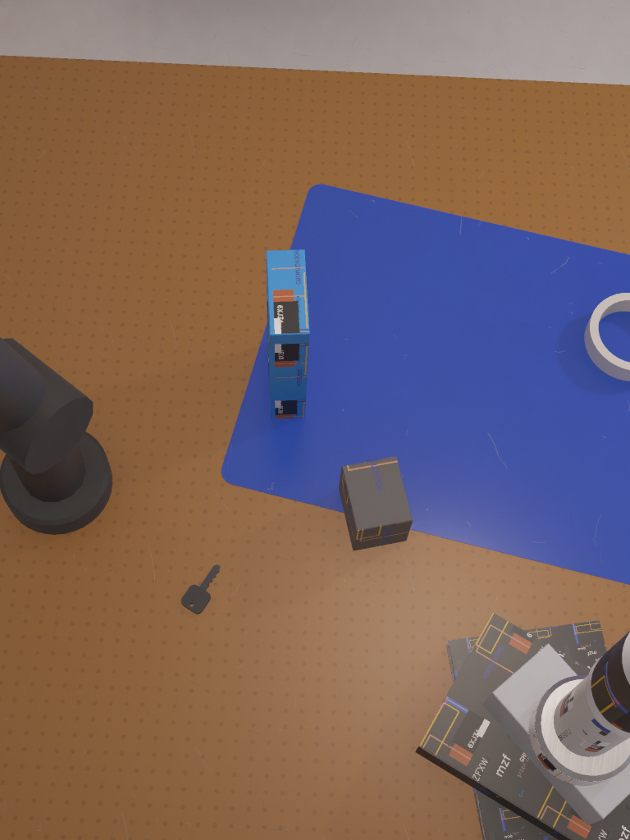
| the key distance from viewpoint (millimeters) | 1129 |
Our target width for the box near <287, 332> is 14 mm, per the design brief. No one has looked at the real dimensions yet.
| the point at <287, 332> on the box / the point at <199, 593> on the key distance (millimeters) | 272 |
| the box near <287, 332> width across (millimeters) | 36 |
